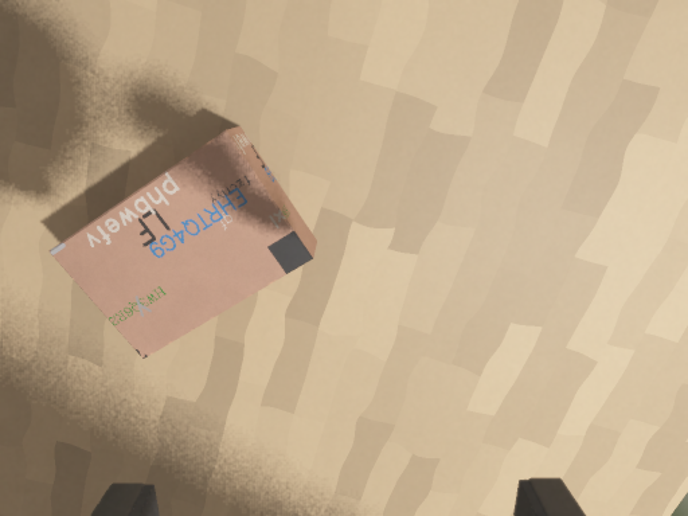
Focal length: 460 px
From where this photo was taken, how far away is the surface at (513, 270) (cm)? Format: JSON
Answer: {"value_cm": 22.2}
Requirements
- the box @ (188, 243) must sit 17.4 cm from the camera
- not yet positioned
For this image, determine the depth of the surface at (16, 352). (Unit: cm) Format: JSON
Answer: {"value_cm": 24.1}
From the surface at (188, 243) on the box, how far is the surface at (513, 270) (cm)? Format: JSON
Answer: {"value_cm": 15.2}
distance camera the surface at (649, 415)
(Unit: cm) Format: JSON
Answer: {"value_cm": 25}
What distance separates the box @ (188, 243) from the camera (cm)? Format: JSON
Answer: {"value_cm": 19.1}
